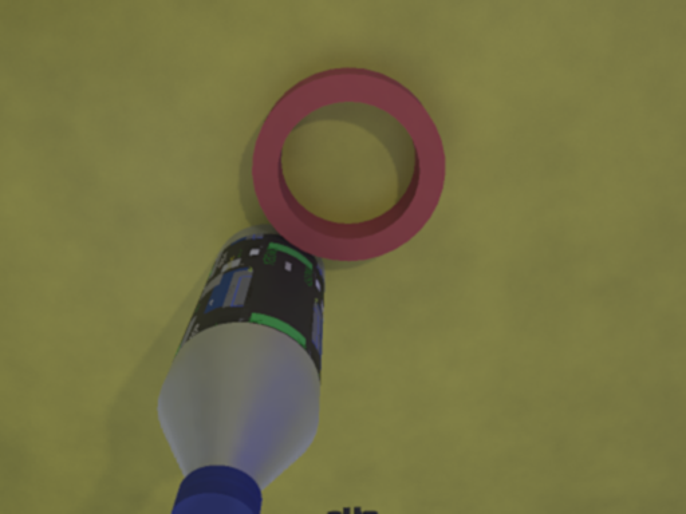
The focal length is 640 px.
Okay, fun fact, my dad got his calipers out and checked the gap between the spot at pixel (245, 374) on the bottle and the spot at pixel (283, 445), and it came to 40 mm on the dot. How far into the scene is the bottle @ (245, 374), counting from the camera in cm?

Relative to the camera, the bottle @ (245, 374) sits at a depth of 32.1 centimetres.

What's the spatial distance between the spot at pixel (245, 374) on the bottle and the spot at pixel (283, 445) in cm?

The vector from the spot at pixel (245, 374) on the bottle to the spot at pixel (283, 445) has a length of 4 centimetres.

